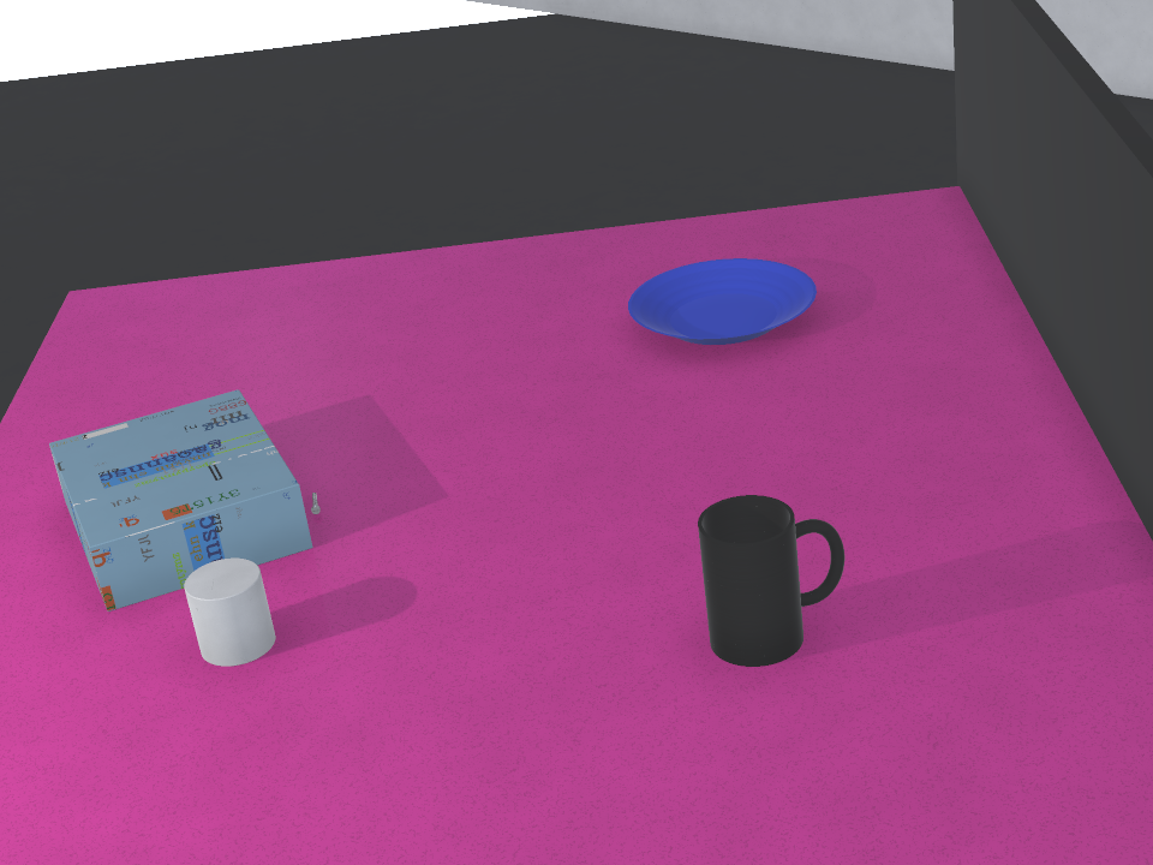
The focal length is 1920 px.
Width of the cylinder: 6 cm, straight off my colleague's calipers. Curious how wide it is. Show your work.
Physical size = 6.0 cm (given)
So the width is 6.0 cm.
